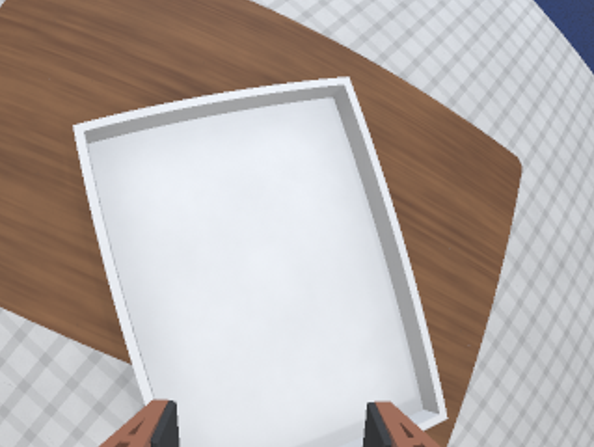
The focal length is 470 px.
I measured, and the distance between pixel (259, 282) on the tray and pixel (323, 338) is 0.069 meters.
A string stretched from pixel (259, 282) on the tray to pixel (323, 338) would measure 0.069 meters.
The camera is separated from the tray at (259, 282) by 0.362 meters.
